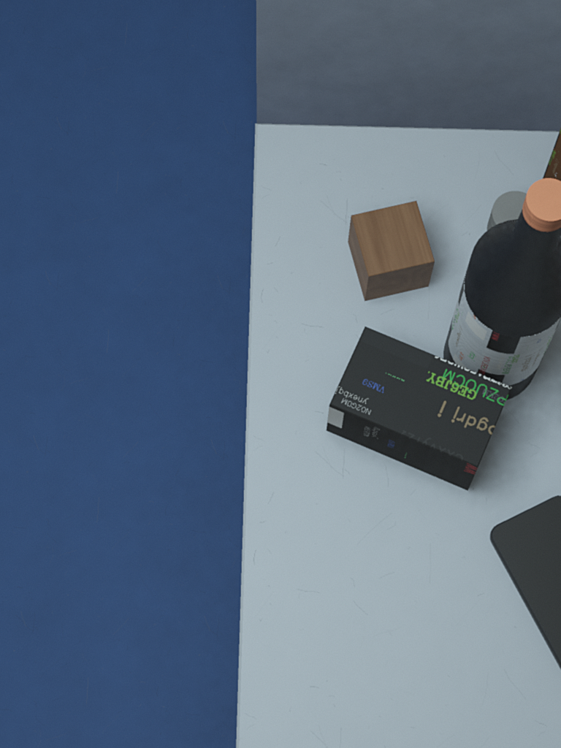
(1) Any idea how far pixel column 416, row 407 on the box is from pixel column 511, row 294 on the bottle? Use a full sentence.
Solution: Taking depth into account, pixel column 416, row 407 on the box and pixel column 511, row 294 on the bottle are 15.2 cm apart.
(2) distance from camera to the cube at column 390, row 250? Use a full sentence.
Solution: The z-distance from the camera to the cube at column 390, row 250 is 135.8 cm.
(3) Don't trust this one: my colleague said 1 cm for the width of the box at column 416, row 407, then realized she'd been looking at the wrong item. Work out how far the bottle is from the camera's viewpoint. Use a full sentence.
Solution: Along the camera's viewing axis, the bottle is 118.4 cm out.
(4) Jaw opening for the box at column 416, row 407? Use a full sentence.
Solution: For the box at column 416, row 407, the width is 12 cm.
